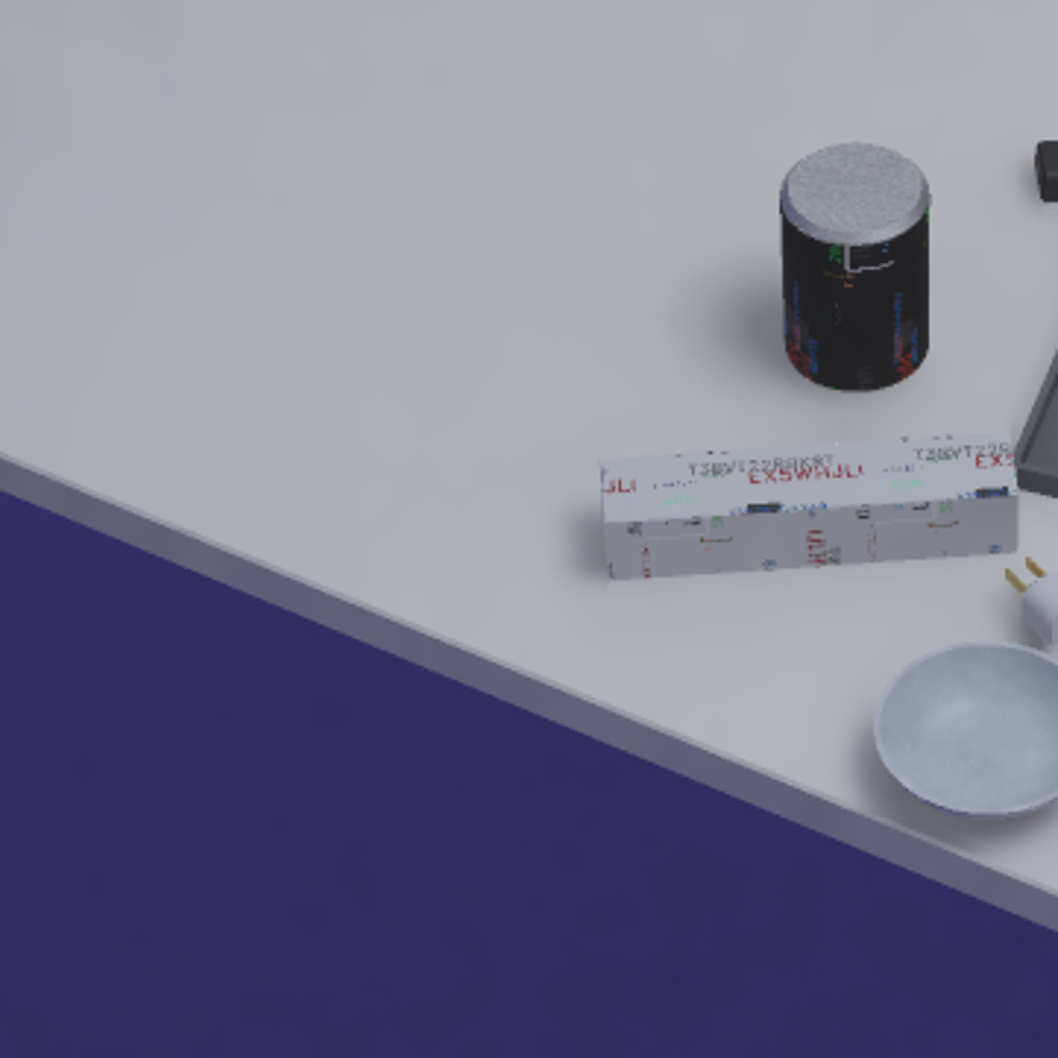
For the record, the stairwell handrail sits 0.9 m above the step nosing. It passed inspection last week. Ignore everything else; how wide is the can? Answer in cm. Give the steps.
Distance ≈ 208.9 cm
Endpoints: (783, 268), (927, 268)
Span in the image = 927 - 783 = 144 px
Focal length ≈ 4210 px
Real span = distance × span in the image / focal length = 208.9 × 144 / 4210 = 7.1 cm
